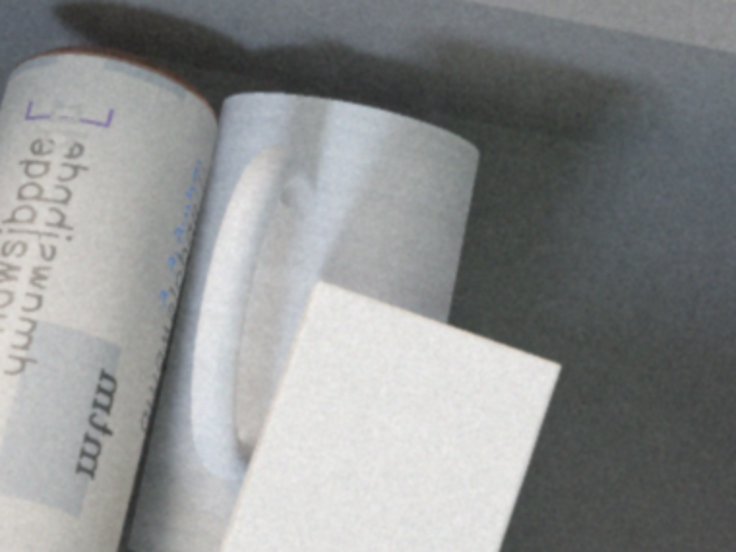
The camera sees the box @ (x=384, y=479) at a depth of 35.5 cm.
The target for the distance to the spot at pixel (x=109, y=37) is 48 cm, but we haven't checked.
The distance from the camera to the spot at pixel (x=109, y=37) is 48.7 cm.
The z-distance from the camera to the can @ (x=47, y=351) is 40.3 cm.
